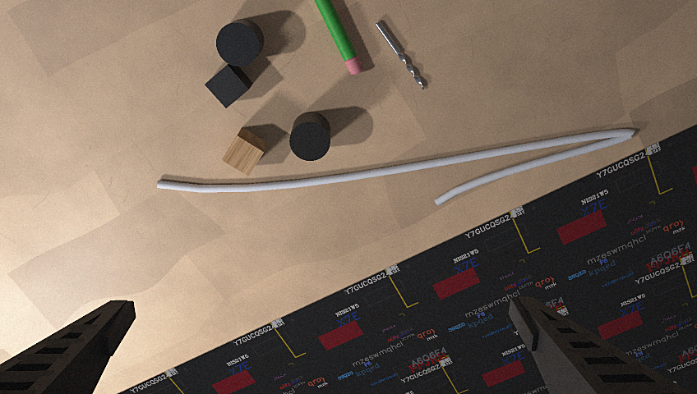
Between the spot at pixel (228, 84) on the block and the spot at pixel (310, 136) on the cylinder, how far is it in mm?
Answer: Around 70 millimeters, point to point.
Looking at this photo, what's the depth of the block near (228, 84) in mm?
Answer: Looks like 388 millimeters.
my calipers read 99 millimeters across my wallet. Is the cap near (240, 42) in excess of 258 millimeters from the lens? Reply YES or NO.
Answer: YES
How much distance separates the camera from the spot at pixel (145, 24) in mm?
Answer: Maybe 392 millimeters.
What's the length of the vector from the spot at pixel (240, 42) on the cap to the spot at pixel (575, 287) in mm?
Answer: 1159 millimeters or so.
